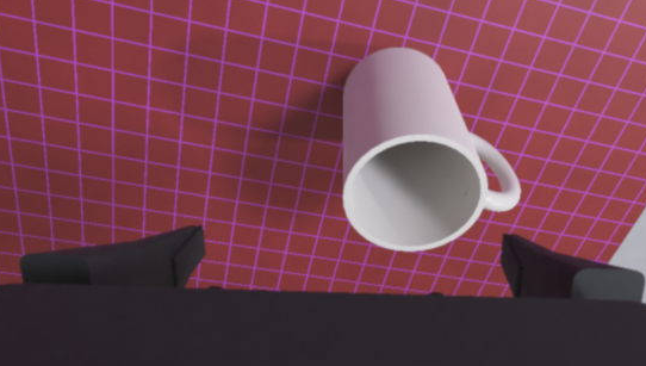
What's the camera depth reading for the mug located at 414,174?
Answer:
0.298 m.
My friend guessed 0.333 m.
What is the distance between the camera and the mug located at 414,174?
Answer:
0.298 m.
